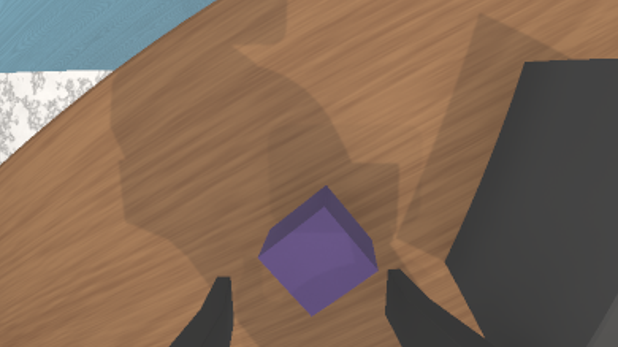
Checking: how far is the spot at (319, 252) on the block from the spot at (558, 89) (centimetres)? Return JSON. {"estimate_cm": 8.9}
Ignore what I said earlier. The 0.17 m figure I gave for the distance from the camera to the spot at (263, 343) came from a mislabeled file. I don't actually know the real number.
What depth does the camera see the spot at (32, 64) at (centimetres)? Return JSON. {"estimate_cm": 56.2}
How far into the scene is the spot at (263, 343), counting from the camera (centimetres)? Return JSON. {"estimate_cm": 17.5}
